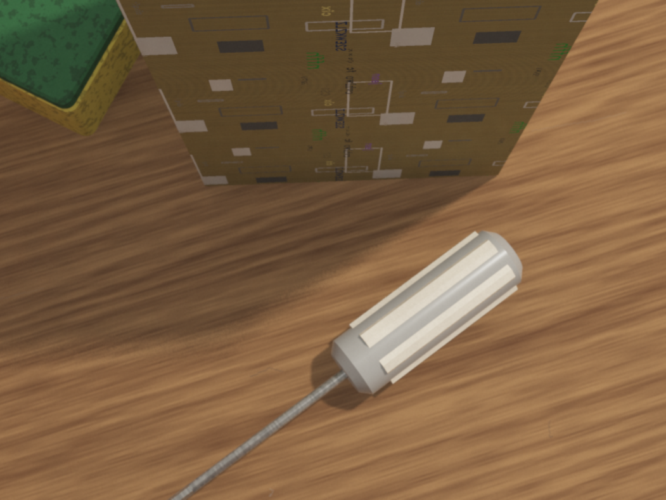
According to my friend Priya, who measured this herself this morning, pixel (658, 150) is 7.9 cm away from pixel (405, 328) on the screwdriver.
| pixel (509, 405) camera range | 24.2 cm |
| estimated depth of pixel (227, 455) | 23.2 cm |
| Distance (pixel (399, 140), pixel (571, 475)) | 8.7 cm |
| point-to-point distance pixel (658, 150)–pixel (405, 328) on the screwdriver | 7.9 cm |
